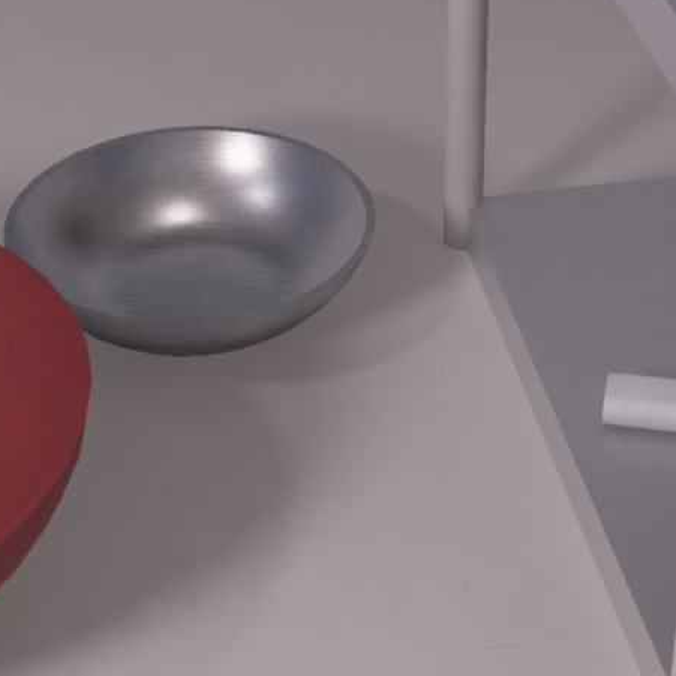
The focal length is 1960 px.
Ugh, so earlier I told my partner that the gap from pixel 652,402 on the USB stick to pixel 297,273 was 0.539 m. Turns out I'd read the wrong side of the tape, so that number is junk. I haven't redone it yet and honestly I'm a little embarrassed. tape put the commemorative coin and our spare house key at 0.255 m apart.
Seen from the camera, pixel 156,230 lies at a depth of 0.66 m.
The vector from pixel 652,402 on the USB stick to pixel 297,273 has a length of 0.142 m.
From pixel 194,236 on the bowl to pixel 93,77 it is 0.128 m.
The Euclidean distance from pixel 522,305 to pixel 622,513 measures 0.1 m.
